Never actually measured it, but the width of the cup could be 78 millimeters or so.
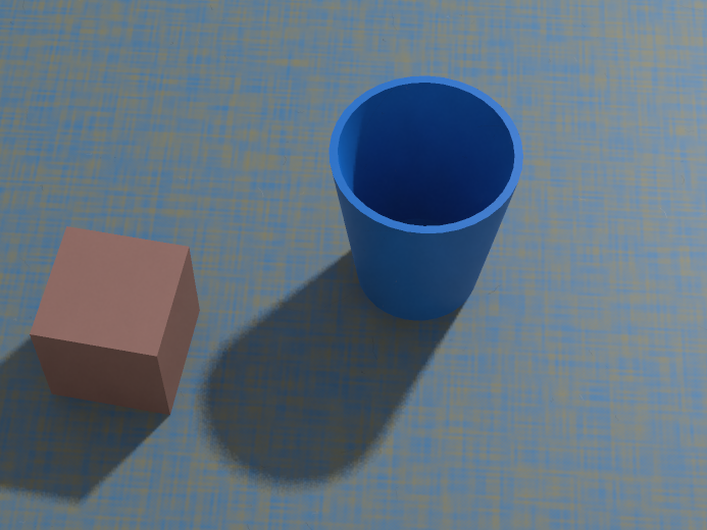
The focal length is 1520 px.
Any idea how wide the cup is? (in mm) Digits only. 63
